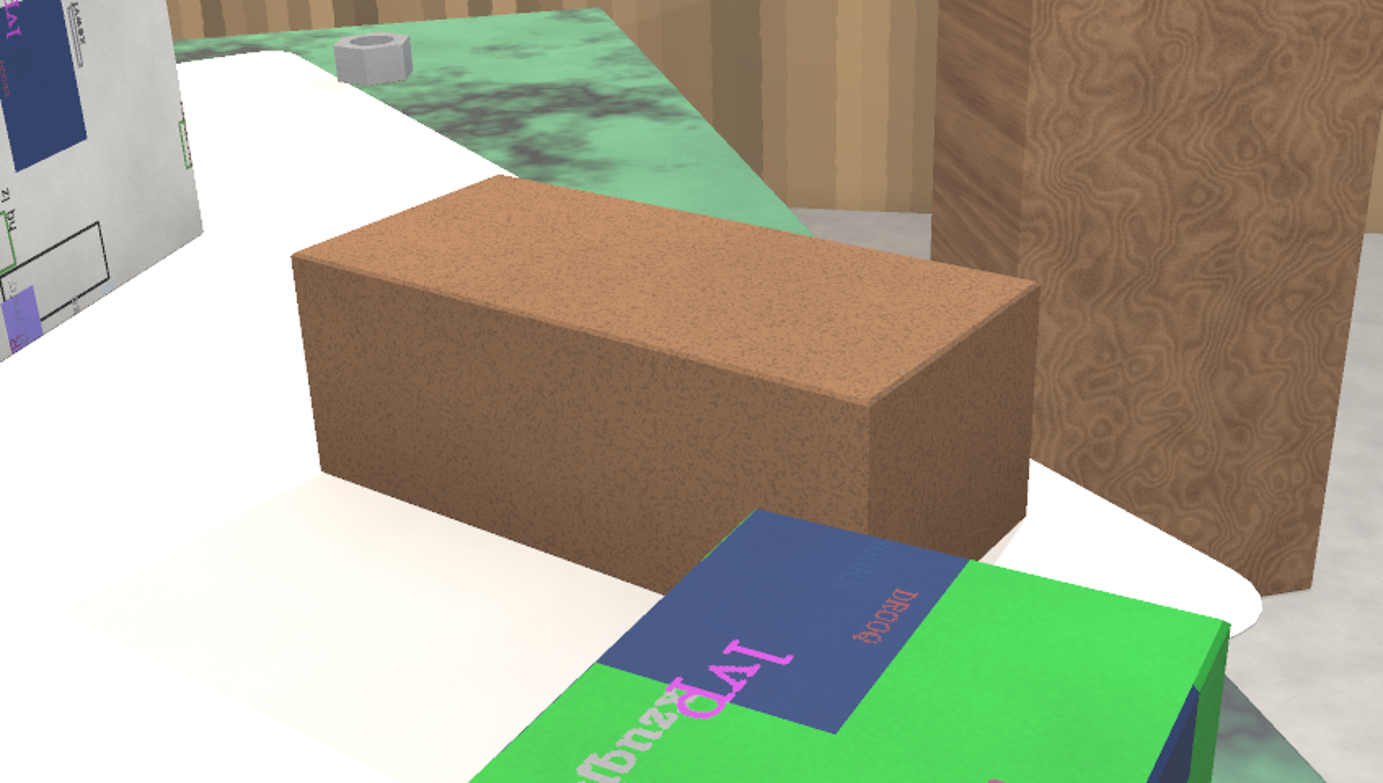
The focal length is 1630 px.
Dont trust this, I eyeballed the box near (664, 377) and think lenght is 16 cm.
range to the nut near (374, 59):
75 cm.
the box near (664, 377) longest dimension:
17 cm.
